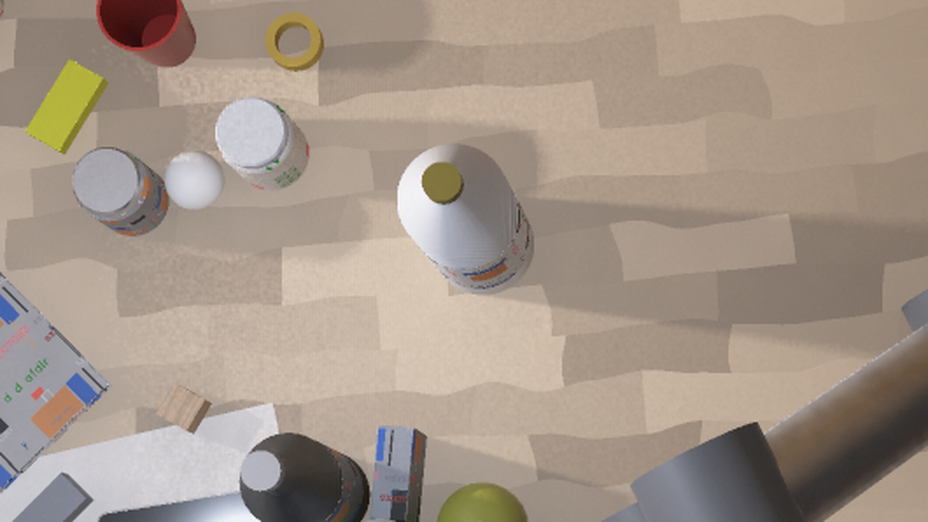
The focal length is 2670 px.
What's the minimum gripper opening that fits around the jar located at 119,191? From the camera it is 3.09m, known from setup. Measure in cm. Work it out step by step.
Distance = 309.0 cm (as stated)
Endpoints: (99, 221), (139, 161)
Apparent size = √((139 − 99)² + (221 − 161)²) = 72 px
Real size = distance × apparent size ÷ focal length = 309.0 × 72 ÷ 2670 = 8.3 cm
